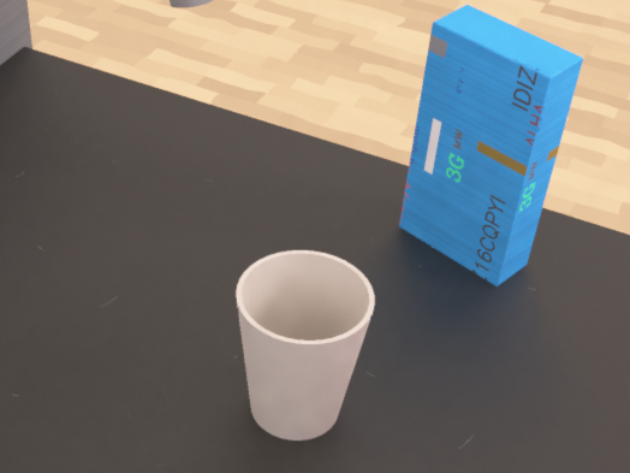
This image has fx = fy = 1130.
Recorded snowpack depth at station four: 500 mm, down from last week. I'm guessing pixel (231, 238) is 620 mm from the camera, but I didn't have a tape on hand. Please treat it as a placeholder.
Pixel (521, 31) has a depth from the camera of 759 mm.
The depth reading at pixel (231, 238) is 848 mm.
